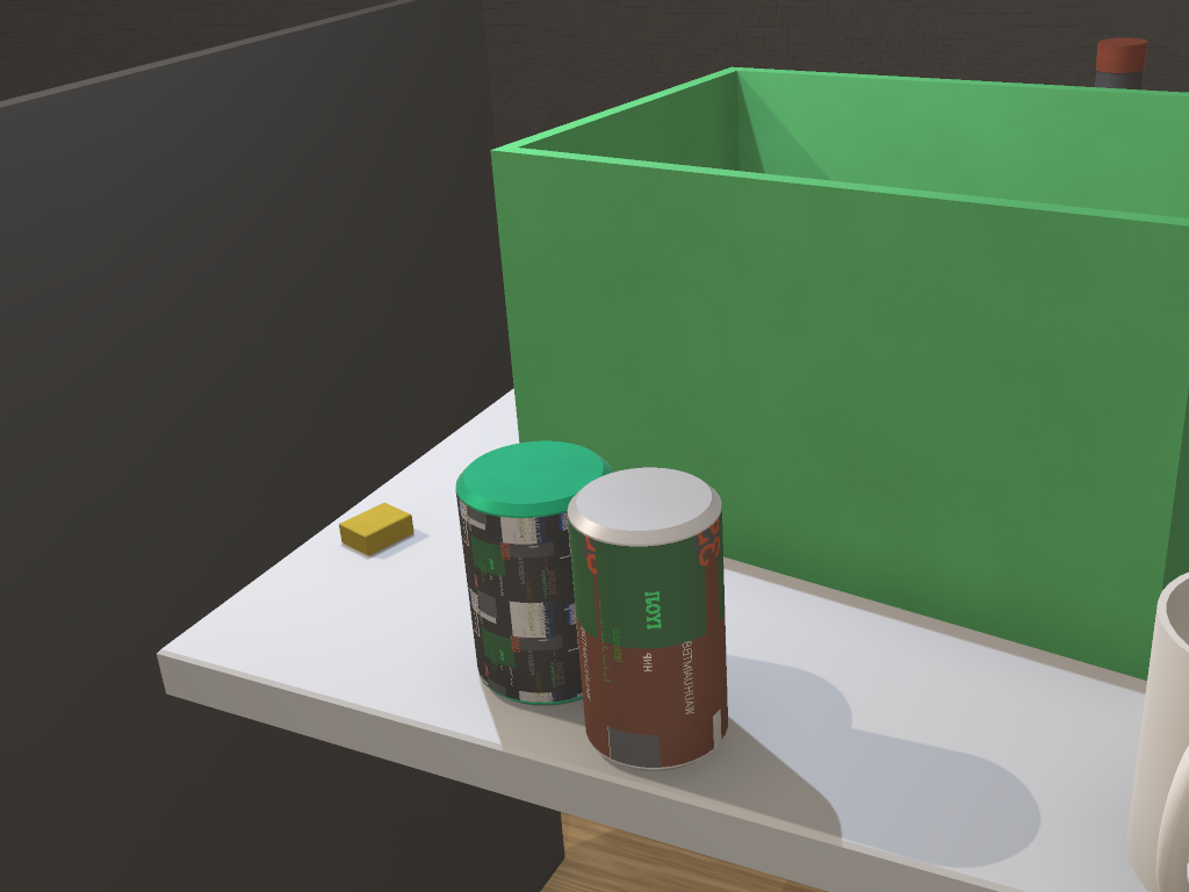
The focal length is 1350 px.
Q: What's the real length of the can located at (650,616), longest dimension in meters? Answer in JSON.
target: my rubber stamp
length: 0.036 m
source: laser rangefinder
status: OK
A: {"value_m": 0.133}
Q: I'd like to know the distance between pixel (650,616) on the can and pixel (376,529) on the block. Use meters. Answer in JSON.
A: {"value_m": 0.28}
